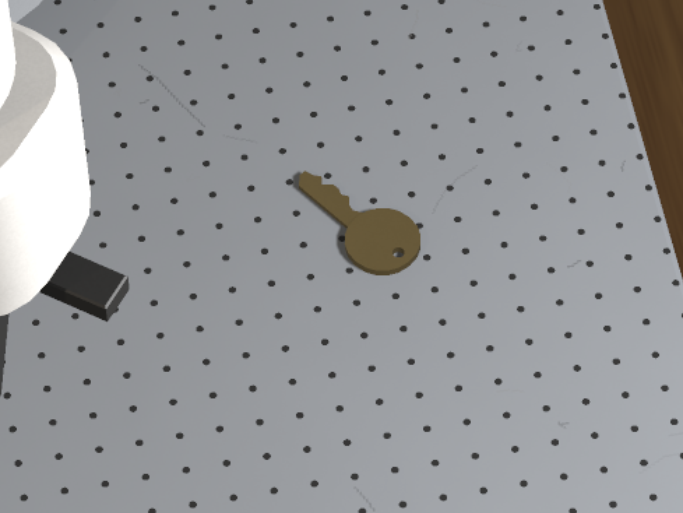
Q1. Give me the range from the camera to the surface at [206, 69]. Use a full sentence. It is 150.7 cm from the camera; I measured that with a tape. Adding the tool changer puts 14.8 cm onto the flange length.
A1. Seen from the camera, the surface at [206, 69] lies at a depth of 150.7 cm.

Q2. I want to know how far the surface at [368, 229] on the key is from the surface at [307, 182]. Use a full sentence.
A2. The surface at [368, 229] on the key and the surface at [307, 182] are 3.2 cm apart.

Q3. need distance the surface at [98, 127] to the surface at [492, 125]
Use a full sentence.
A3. The vector from the surface at [98, 127] to the surface at [492, 125] has a length of 14.9 cm.

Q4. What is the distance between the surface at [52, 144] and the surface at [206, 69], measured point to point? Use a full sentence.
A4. The straight-line distance between the surface at [52, 144] and the surface at [206, 69] is 54 cm.

